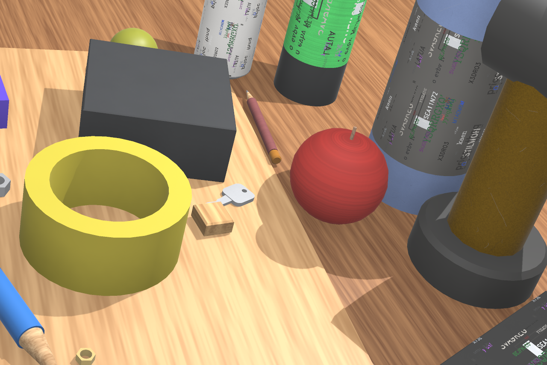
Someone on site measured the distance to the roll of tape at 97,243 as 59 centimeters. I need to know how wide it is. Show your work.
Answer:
Depth ≈ 59.0 cm, as given
Edge pixels: (22, 198), (183, 233)
Span in pixels = sqrt((183 - 22)^2 + (233 - 198)^2) = 165 px
Focal length ≈ 940 px
Real span = depth * span in pixels / focal length = 59.0 * 165 / 940 = 10.4 cm
